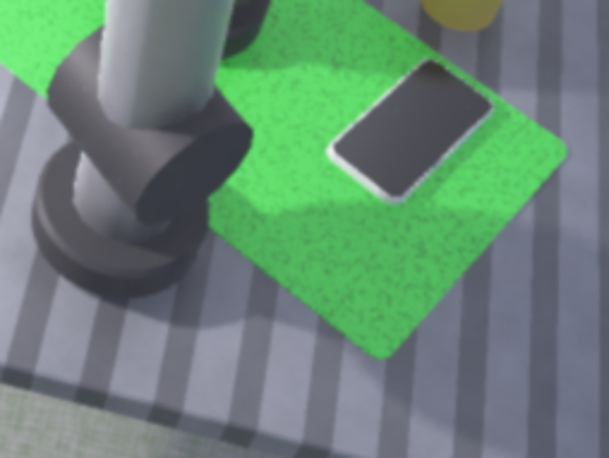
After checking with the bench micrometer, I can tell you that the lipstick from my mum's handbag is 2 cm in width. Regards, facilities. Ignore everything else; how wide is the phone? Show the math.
Distance ≈ 118.9 cm
Edges: (379, 98), (442, 161)
Size in the image = √((442 − 379)² + (161 − 98)²) = 89 px
Focal length ≈ 1550 px
Actual size = distance × size in the image ÷ focal length = 118.9 × 89 ÷ 1550 = 6.8 cm
